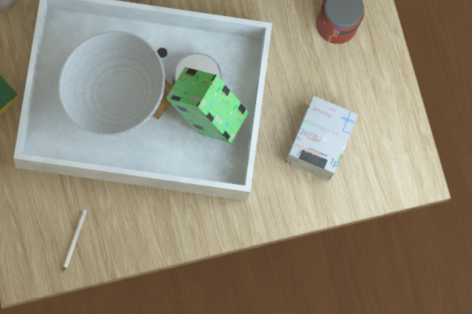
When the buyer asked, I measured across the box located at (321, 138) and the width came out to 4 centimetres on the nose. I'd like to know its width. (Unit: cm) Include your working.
True span = 4.0 cm (your figure)
No estimate is needed, so the answer is 4.0 cm.
